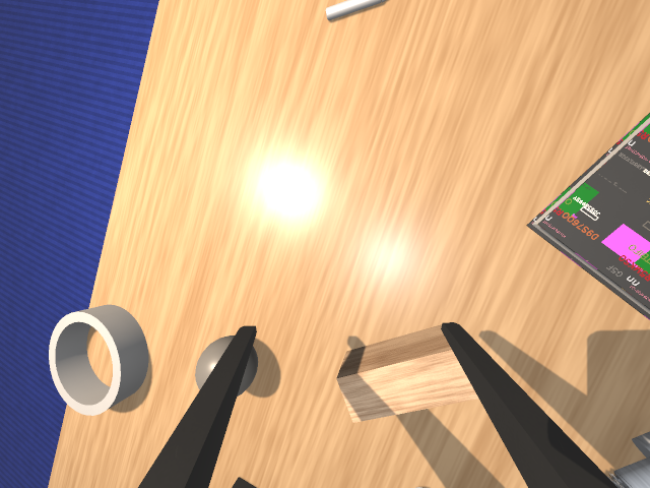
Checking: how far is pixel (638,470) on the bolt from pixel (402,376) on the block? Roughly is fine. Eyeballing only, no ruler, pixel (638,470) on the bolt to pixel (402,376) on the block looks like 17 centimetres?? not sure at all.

12 centimetres

